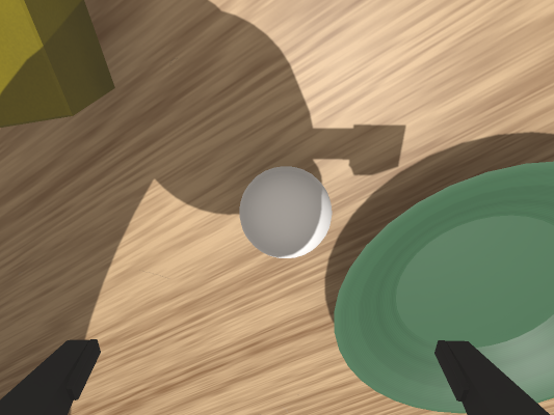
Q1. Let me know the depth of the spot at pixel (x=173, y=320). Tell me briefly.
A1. It's roughly 9.1 inches from the lens.

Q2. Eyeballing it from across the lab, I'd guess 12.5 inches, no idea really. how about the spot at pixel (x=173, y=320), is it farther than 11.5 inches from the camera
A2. No.

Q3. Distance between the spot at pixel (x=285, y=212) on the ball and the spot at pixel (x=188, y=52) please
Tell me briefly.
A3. Somewhere around 2.9 inches.

